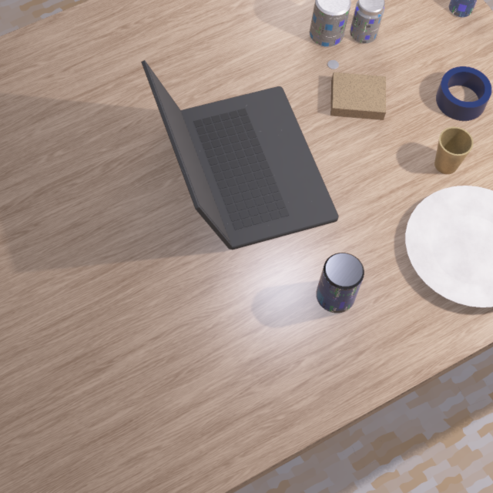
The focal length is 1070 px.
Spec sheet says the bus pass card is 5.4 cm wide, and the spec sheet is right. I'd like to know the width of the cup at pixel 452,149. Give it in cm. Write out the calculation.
Distance from the camera ≈ 211.9 cm
Opposite edges: (436, 168), (464, 130)
Size in pixels = √((464 − 436)² + (168 − 130)²) = 47 px
Actual size = distance from the camera × size in pixels ÷ focal length = 211.9 × 47 ÷ 1070 = 9.3 cm
